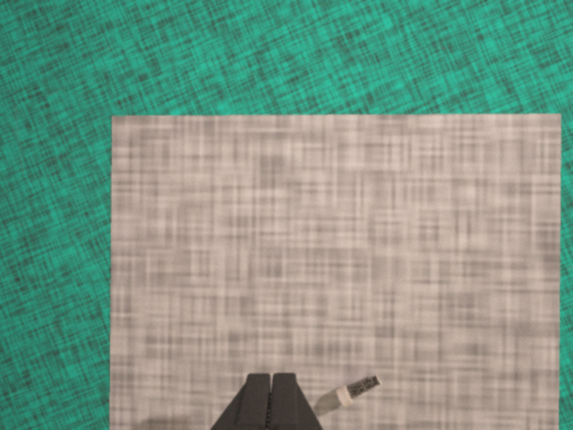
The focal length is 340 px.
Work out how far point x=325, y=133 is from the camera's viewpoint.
18.1 cm.
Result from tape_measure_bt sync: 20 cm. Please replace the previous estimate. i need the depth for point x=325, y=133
20 cm.
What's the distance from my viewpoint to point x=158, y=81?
20.5 cm.
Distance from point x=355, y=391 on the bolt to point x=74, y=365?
17 cm.
